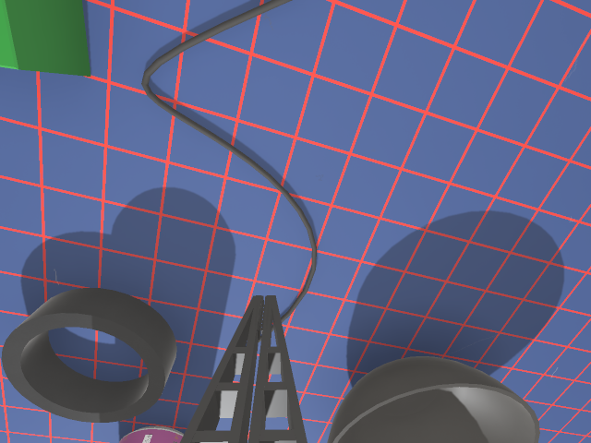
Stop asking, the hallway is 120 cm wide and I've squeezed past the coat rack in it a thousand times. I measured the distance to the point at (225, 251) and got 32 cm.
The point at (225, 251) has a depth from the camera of 32 cm.
